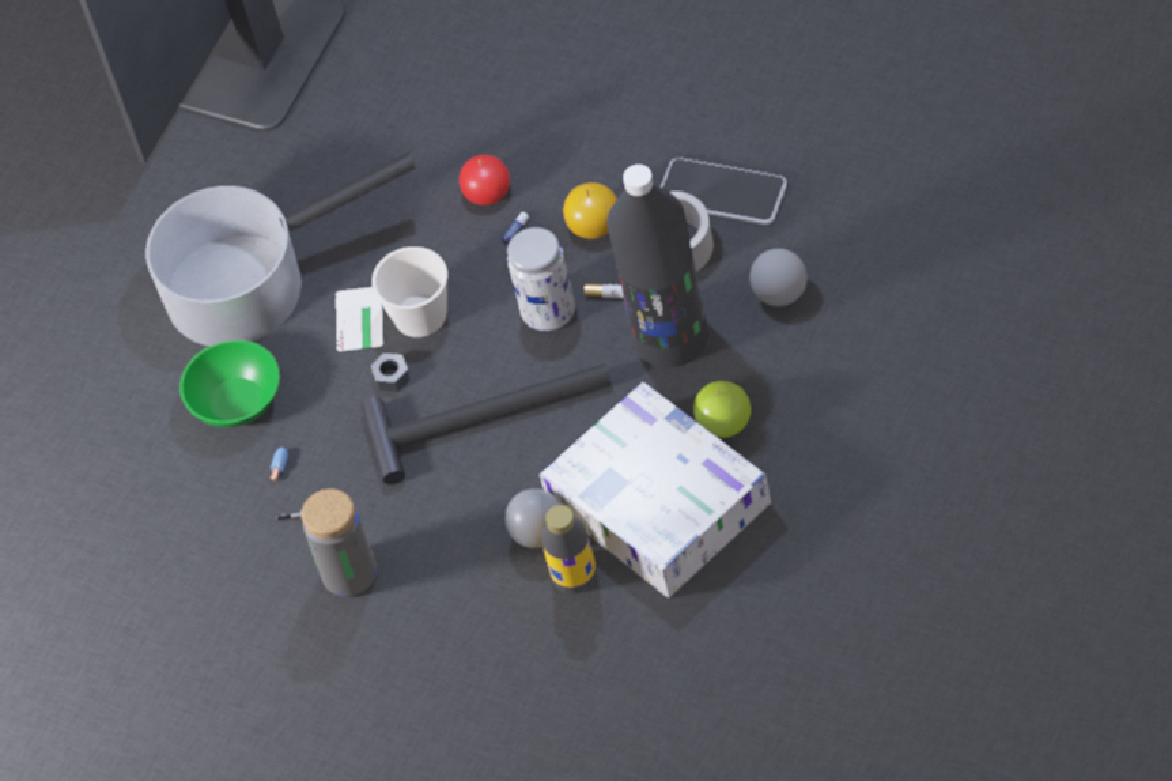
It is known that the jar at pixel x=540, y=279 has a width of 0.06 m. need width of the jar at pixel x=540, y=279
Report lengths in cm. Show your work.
Actual size ~ 6.0 cm, as given
So the width is 6.0 cm.
